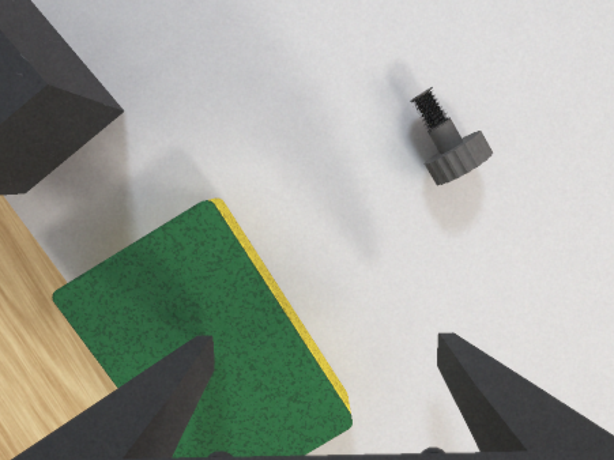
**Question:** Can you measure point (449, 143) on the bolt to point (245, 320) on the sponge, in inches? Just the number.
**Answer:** 3.9

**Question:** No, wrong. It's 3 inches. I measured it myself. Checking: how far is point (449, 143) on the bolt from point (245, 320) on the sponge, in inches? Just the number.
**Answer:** 3

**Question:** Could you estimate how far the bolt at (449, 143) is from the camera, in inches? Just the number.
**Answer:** 4.9

